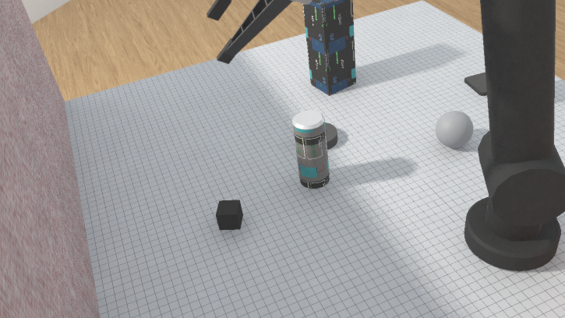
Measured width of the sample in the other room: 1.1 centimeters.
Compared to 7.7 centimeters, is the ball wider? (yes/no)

No.

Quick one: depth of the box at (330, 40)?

Approx. 112.4 centimeters.

